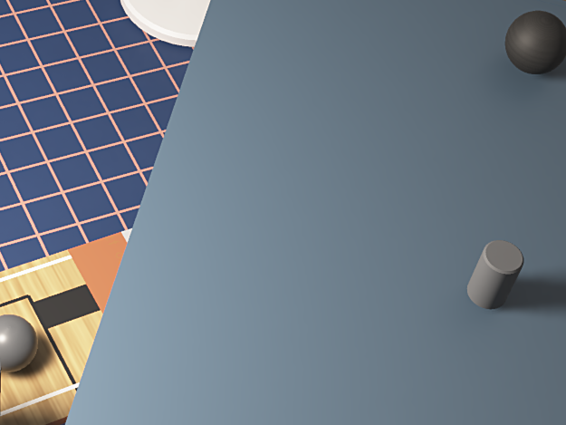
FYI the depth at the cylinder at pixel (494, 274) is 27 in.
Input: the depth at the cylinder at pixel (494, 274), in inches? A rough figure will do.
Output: 27 in.
